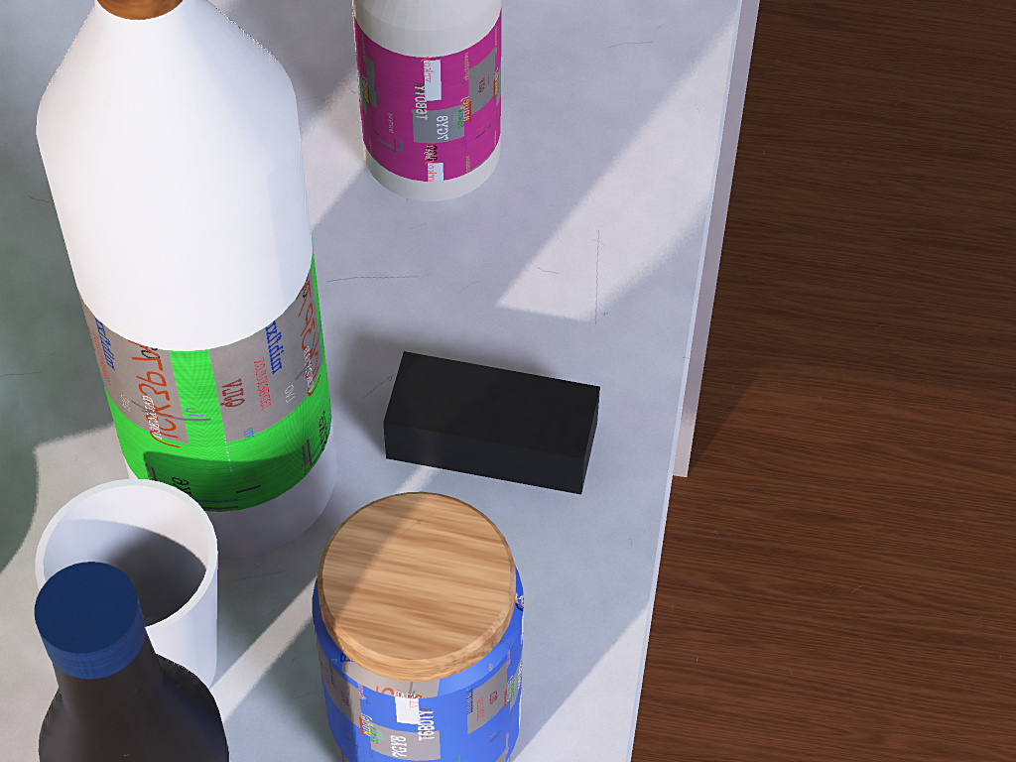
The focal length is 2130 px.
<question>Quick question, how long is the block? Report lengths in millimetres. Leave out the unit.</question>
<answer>88</answer>
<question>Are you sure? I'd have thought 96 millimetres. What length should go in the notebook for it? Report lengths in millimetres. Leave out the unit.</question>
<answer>88</answer>
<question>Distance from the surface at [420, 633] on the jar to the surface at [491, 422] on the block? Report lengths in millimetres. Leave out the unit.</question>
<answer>176</answer>
